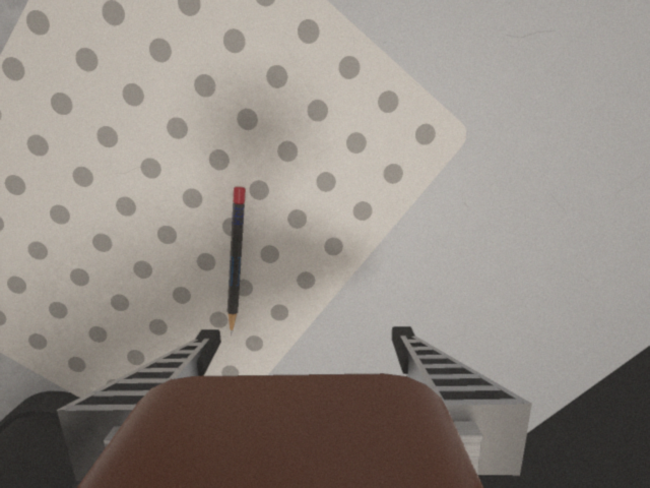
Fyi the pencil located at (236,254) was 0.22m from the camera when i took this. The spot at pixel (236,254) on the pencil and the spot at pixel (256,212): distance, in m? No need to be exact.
0.03m
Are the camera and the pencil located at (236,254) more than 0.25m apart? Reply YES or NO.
NO
